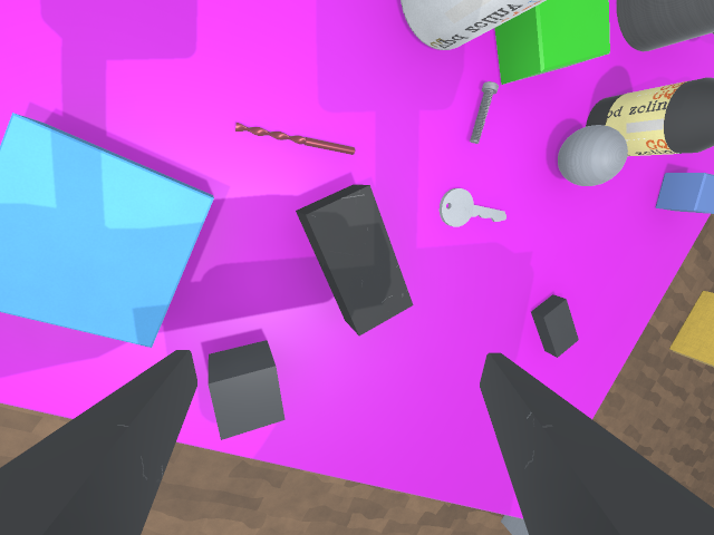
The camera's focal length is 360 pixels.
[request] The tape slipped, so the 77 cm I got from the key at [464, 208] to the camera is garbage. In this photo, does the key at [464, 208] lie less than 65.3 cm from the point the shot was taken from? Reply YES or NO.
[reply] YES
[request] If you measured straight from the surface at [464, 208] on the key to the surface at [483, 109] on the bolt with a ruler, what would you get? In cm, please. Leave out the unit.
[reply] 6.1
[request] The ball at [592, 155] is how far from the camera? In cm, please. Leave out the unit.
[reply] 23.1
